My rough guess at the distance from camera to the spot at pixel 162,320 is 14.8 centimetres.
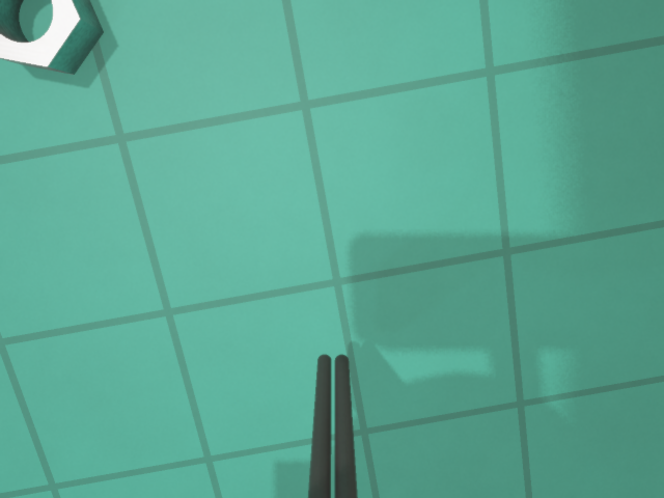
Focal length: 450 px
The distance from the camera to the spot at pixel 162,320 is 14.5 centimetres.
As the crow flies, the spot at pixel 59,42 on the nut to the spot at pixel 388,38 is 8.7 centimetres.
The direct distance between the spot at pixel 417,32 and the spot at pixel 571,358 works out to 11.7 centimetres.
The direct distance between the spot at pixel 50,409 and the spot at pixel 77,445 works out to 1.6 centimetres.
